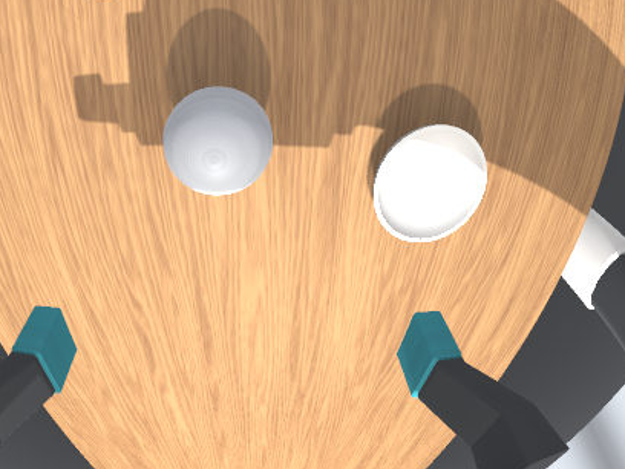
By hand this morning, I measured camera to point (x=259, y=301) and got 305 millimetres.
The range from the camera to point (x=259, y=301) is 305 millimetres.
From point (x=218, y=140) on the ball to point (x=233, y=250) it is 121 millimetres.
